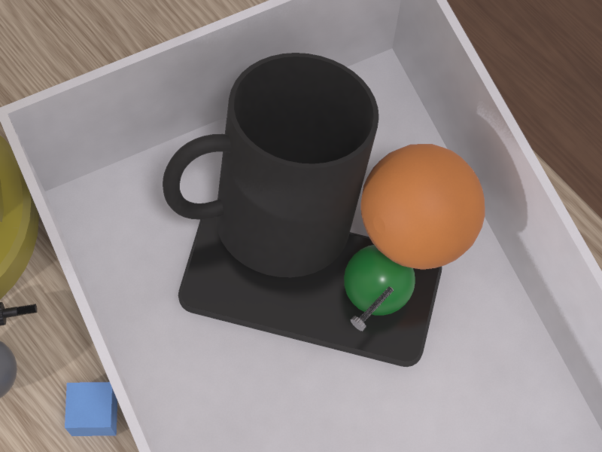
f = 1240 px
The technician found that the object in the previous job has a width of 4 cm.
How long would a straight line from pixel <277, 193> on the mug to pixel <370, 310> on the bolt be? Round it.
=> 9 cm
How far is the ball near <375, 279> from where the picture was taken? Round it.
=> 73 cm
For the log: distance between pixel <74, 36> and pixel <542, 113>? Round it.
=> 85 cm
